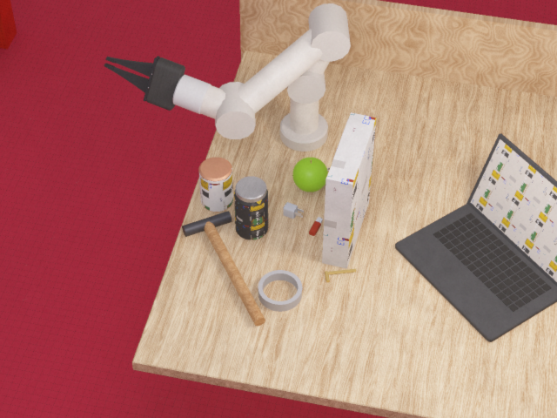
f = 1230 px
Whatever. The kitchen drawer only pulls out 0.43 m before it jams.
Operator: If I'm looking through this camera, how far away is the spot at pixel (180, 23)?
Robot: About 4.26 m.
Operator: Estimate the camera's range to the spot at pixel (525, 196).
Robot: I'd say 2.67 m.
